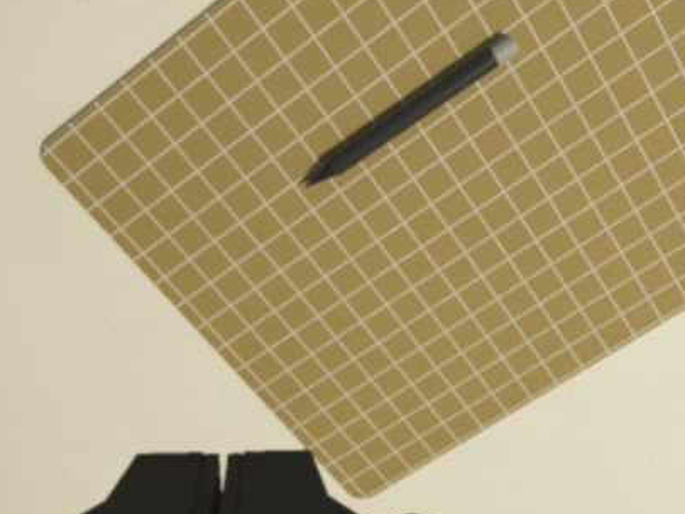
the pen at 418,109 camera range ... 348 mm
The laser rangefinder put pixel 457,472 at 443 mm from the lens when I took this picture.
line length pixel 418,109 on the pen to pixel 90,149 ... 152 mm
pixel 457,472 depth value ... 443 mm
